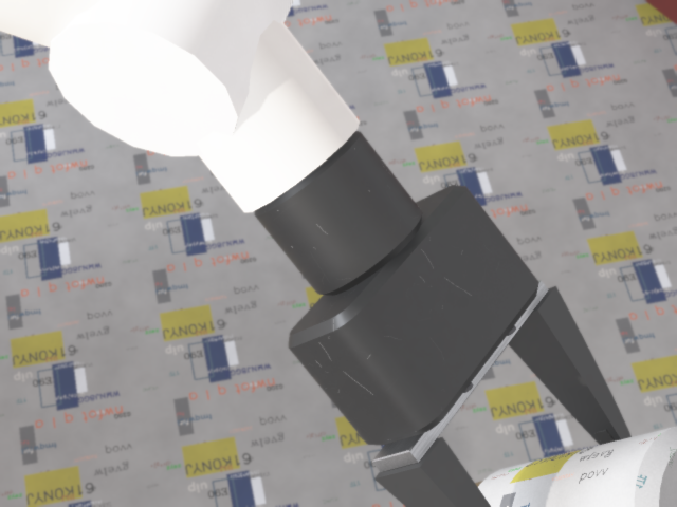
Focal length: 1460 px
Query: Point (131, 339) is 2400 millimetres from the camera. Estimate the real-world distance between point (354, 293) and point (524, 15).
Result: Around 2160 millimetres.
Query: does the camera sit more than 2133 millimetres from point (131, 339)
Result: Yep.
